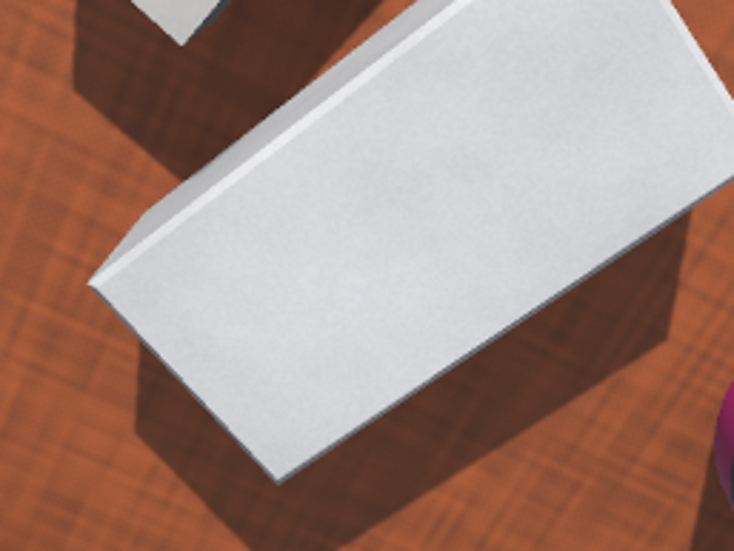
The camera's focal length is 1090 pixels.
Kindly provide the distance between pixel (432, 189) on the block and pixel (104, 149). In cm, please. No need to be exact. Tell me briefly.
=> Just about 8 centimeters.
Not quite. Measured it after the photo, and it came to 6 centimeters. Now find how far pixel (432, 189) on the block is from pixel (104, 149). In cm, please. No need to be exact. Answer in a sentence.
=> No need to estimate: it's 6 centimeters.
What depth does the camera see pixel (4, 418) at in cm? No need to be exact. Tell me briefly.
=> Depth: 19 centimeters.
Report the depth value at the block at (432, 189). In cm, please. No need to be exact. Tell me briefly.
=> 14 centimeters from the camera.
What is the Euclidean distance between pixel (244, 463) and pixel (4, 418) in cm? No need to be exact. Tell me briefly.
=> Straight line: 4 centimeters.
